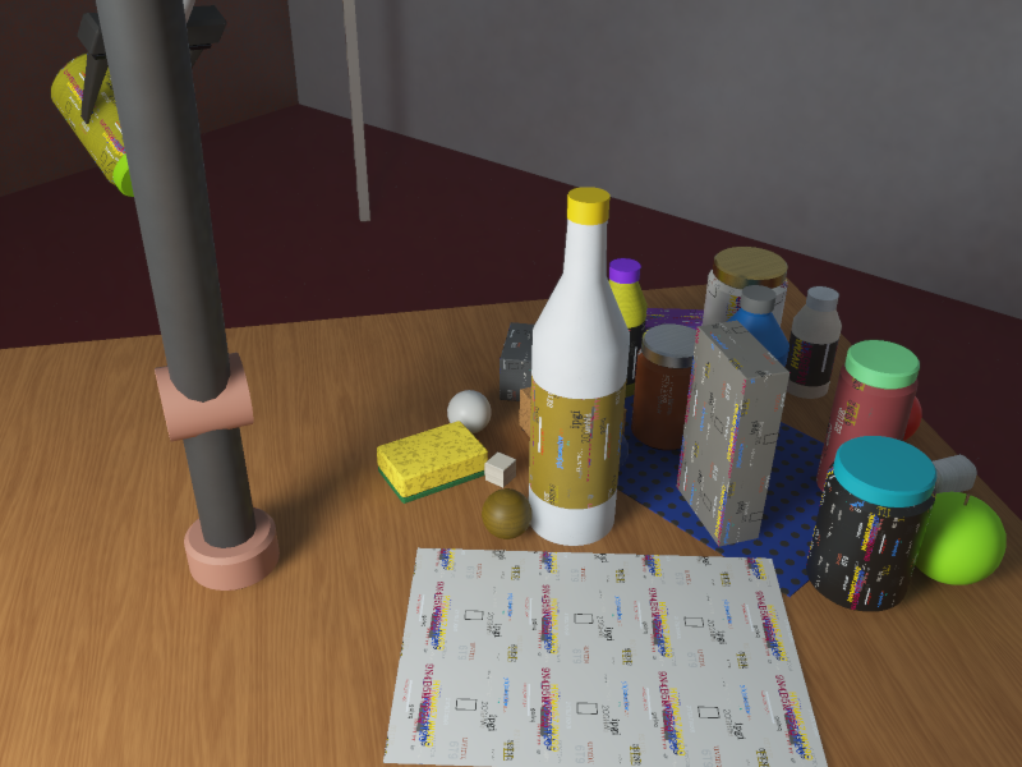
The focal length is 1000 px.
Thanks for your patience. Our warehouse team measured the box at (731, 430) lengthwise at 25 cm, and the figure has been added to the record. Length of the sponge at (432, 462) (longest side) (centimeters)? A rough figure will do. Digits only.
13

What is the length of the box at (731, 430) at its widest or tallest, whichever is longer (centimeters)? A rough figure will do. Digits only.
25

